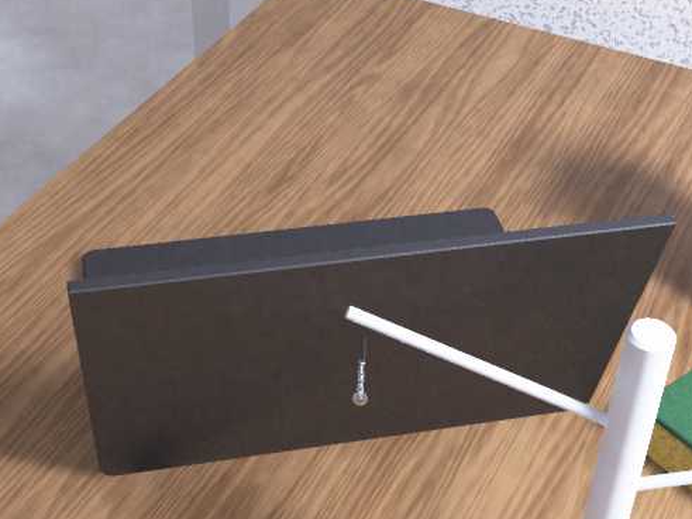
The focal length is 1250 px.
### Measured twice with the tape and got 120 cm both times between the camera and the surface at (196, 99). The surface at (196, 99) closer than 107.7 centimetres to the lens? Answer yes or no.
no

